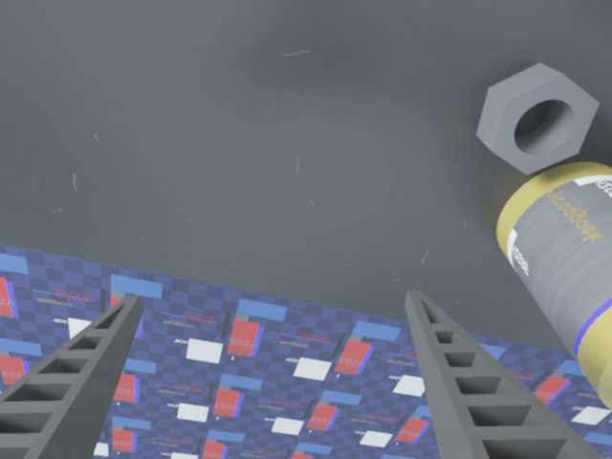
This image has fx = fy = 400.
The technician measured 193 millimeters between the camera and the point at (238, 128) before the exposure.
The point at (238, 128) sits 193 millimeters from the camera.
